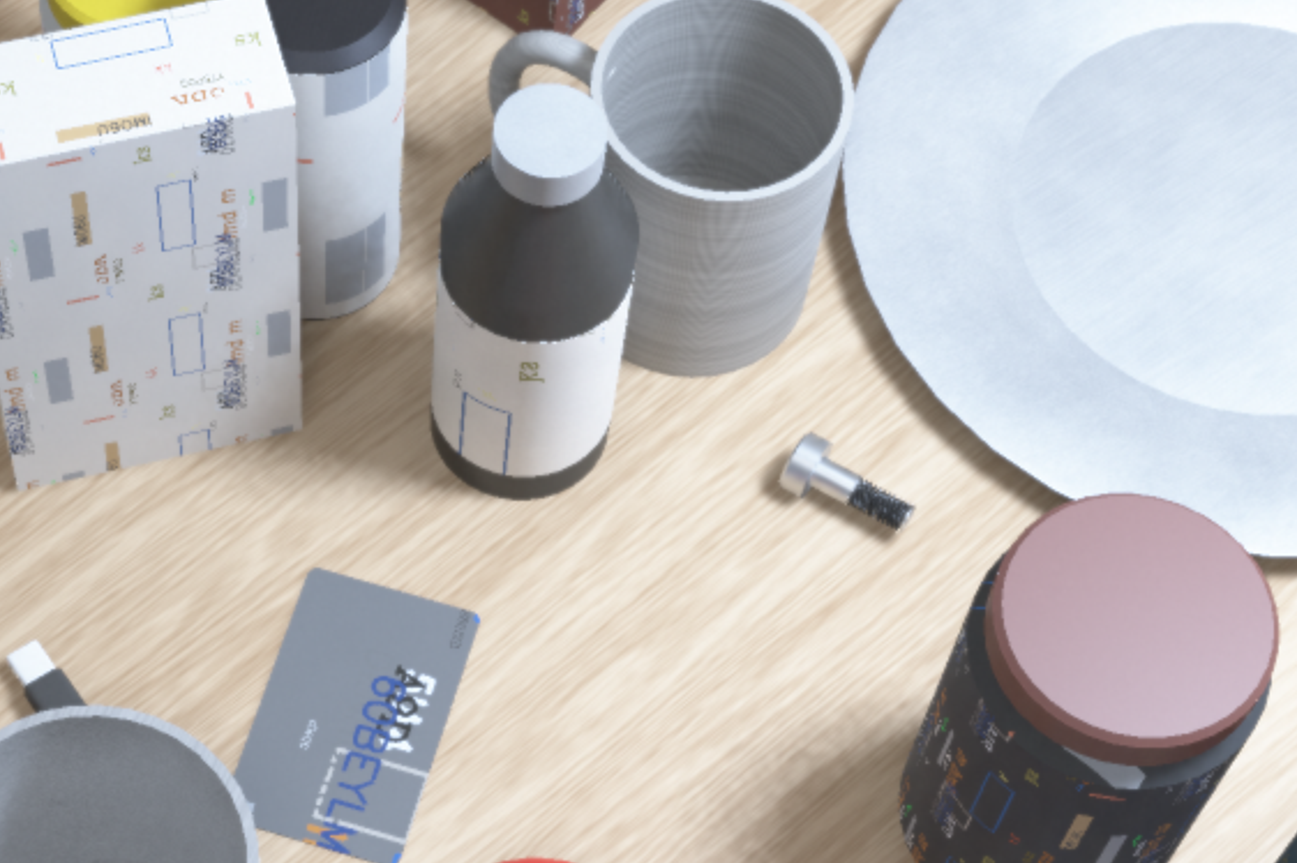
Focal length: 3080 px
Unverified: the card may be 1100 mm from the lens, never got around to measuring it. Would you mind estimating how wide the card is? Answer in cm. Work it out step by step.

Depth ≈ 90.4 cm
Endpoints: (265, 686), (436, 743)
Apparent span = √((436 - 265)² + (743 - 686)²) = 180 px
Real span = depth × apparent span / focal length = 90.4 × 180 / 3080 = 5.3 cm
